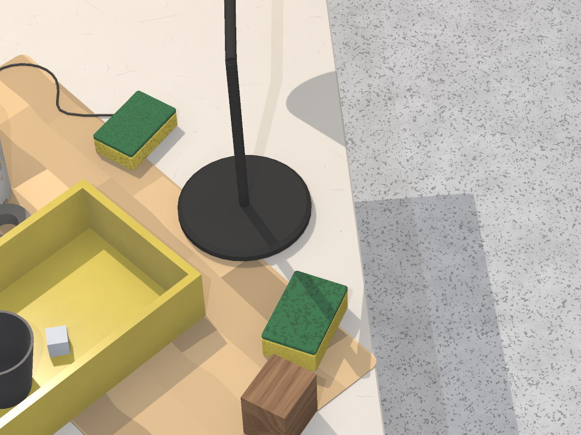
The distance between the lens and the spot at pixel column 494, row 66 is 10.6 feet.
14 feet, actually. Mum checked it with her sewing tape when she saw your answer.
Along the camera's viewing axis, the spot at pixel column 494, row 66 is 14 feet out.
